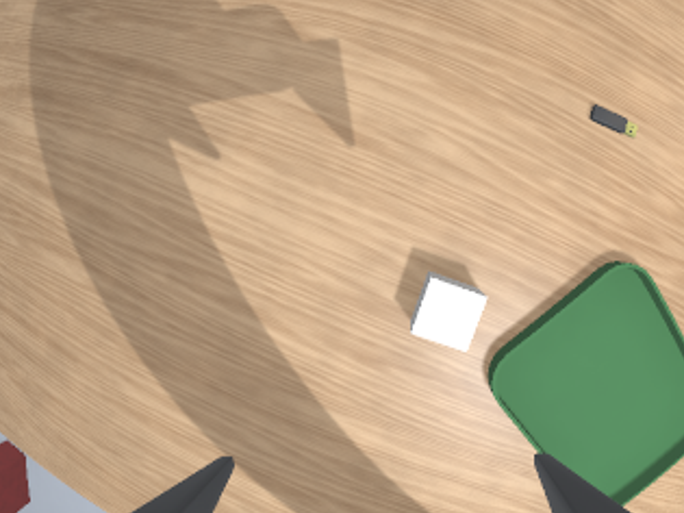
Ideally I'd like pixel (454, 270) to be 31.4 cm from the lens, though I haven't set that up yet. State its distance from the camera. Around 33.7 cm
